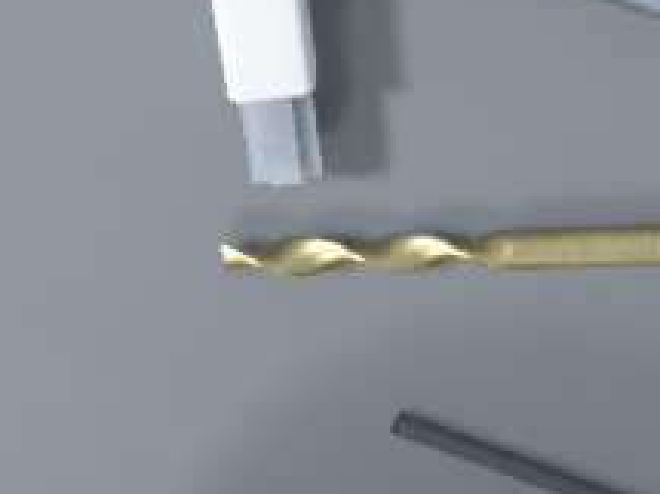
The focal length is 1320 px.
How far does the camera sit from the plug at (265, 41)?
I'd say 202 mm.
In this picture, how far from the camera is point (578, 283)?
Estimated at 237 mm.
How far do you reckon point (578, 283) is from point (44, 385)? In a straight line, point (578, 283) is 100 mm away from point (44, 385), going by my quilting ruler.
No need to estimate: it's 100 mm.
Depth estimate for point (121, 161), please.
That's 226 mm.
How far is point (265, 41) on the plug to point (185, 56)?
It comes to 21 mm.
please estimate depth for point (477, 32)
That's 217 mm.
